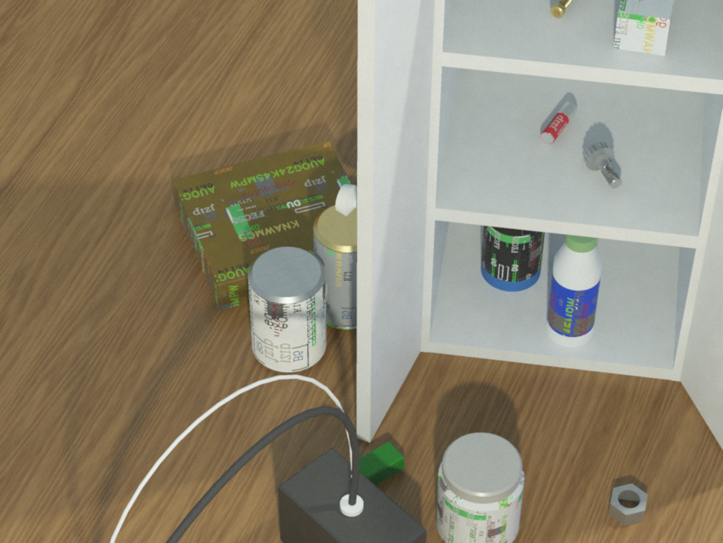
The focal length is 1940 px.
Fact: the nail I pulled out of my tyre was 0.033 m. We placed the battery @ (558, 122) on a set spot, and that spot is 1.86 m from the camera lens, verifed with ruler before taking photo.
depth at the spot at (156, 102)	2.2 m.
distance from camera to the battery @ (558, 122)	1.86 m.
